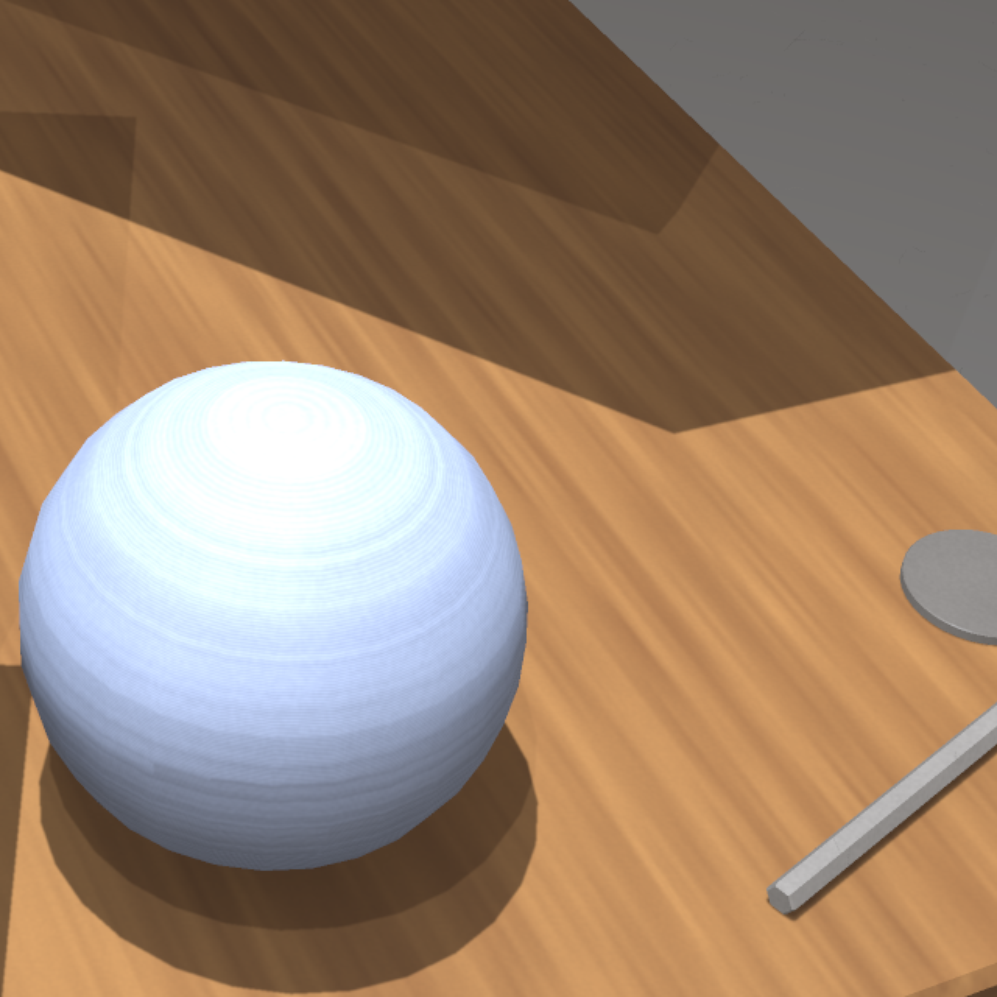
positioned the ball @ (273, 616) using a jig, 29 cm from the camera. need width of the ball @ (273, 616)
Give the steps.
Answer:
Distance = 29.0 cm (as stated)
Endpoints: (19, 616), (527, 616)
Size in pixels = 527 - 19 = 508 px
Focal length ≈ 2300 px
True size = distance * size in pixels / focal length = 29.0 * 508 / 2300 = 6.4 cm
